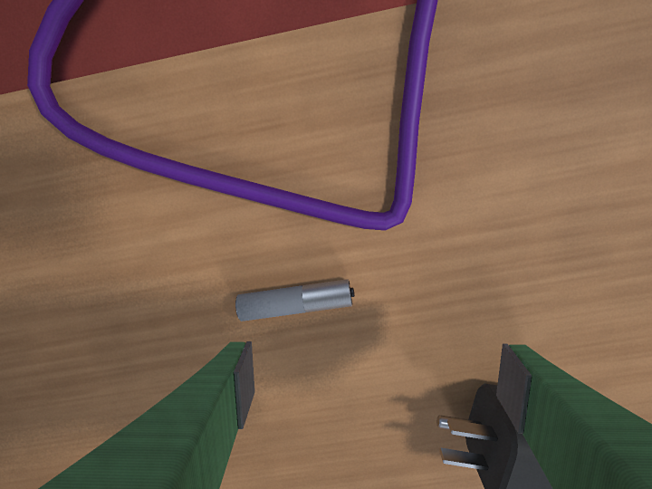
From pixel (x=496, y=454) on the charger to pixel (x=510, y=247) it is 75 millimetres.
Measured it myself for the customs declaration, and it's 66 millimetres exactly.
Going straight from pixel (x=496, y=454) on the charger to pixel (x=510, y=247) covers 66 millimetres.
